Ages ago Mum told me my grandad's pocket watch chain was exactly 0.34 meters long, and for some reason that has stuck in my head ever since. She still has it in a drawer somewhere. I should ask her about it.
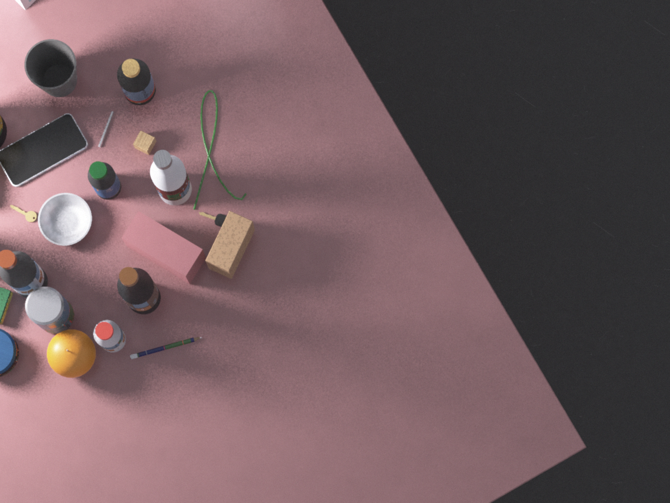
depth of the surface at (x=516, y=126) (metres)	3.71
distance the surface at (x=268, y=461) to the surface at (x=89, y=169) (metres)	0.59
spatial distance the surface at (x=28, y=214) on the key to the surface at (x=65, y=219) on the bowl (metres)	0.07
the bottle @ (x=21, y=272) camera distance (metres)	2.75
